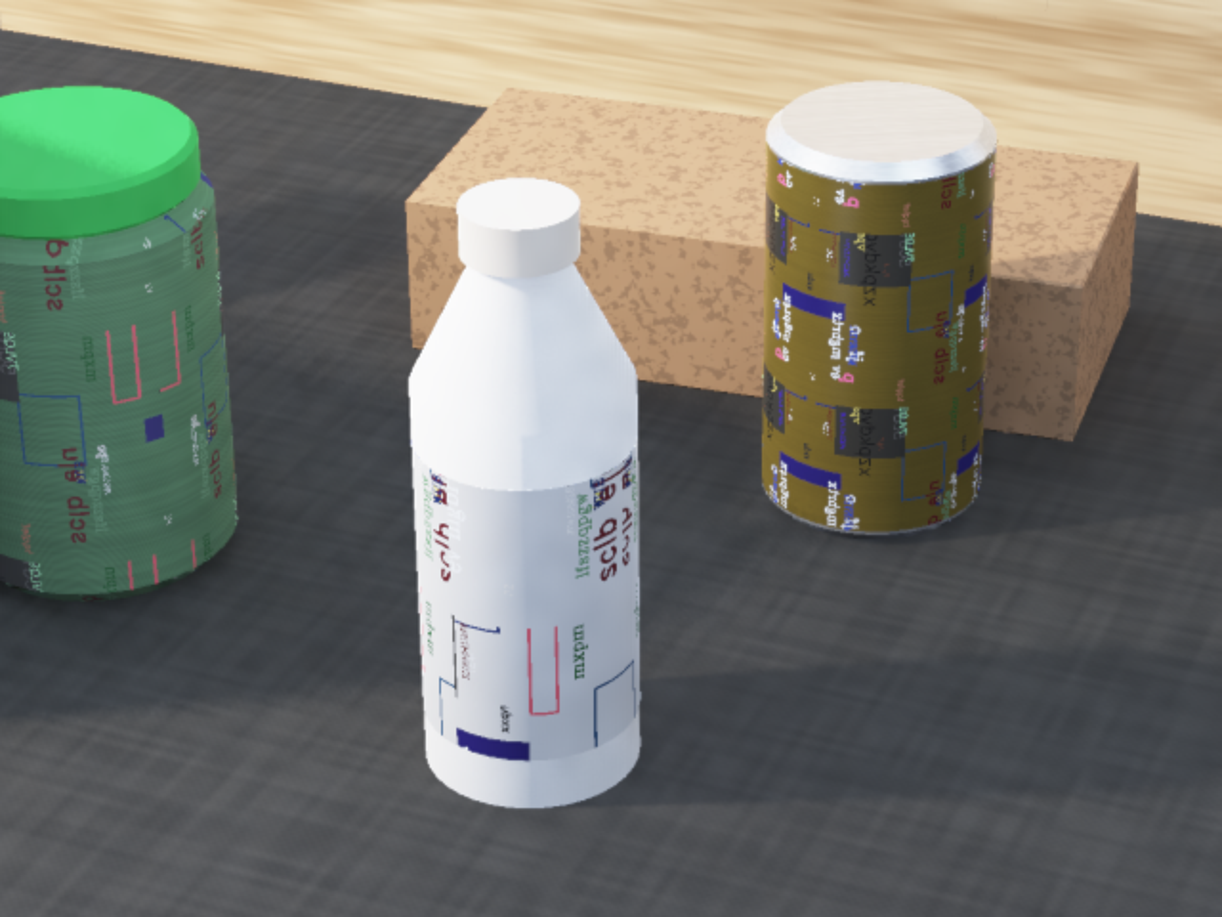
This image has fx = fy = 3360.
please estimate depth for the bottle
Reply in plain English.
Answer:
0.833 meters.
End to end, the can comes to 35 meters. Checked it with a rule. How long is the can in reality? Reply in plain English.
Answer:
I think there's been a mix-up: it looks like 0.133 meters, not 35 meters.
